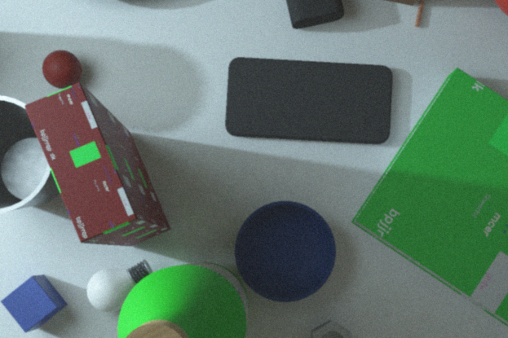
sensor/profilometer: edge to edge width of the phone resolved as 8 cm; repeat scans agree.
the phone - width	8 cm
